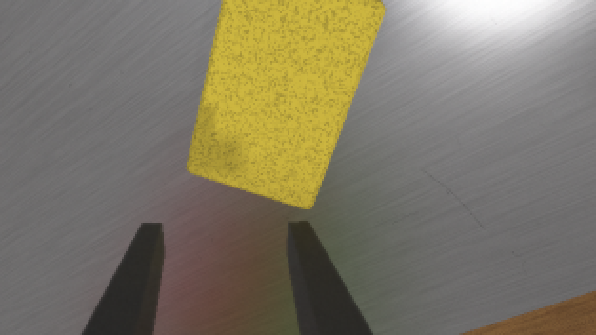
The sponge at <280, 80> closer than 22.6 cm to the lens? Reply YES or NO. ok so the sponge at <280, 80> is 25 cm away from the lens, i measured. NO
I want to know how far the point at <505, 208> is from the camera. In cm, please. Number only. 30.9
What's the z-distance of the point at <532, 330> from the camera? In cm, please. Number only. 143.7
